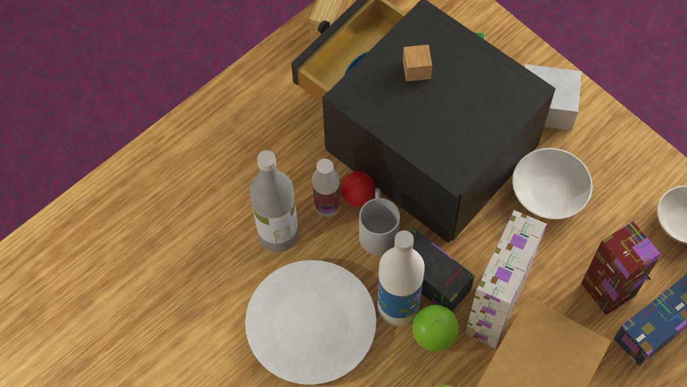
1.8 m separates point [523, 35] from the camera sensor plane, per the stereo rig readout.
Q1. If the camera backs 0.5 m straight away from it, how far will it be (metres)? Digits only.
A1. 2.3

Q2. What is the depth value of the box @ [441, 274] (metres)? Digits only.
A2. 1.6

